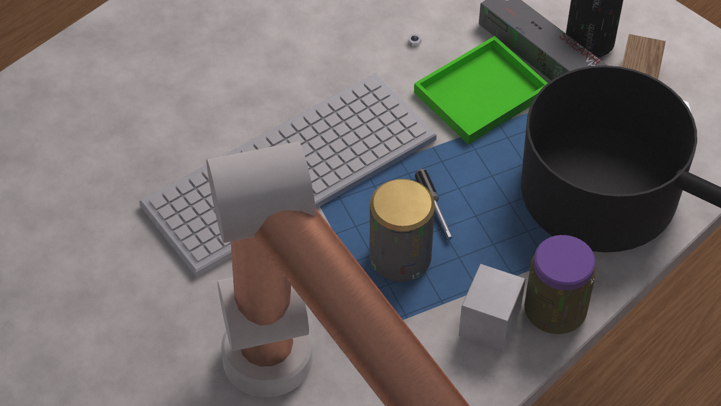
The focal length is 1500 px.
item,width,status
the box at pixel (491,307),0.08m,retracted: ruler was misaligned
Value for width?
0.07m
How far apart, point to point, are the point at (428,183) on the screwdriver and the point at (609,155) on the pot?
0.24m
